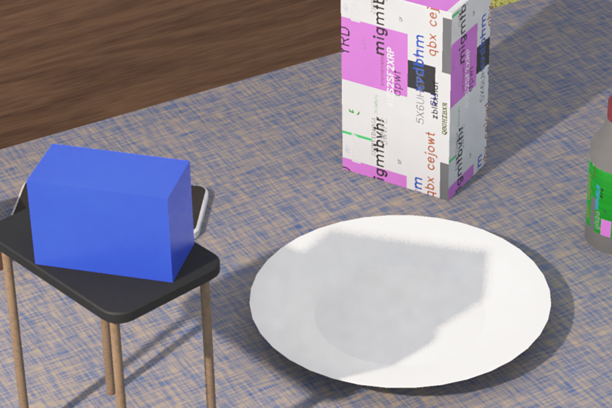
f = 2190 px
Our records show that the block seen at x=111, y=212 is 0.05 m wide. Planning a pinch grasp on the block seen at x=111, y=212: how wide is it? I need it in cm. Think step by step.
Actual size: about 5.0 cm (given)
Answer: 5.0 cm
